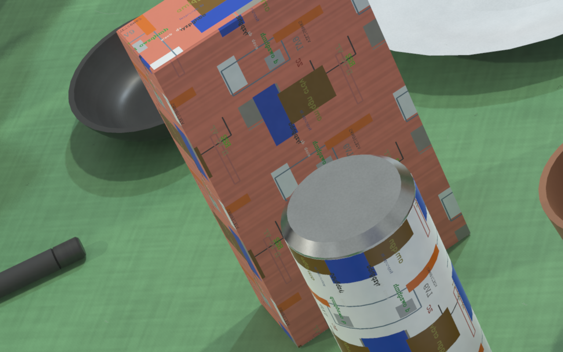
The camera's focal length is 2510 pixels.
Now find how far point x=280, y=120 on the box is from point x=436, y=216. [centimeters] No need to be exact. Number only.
10
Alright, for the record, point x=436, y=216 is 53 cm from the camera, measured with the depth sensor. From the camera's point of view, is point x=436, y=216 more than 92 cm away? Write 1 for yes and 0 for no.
0
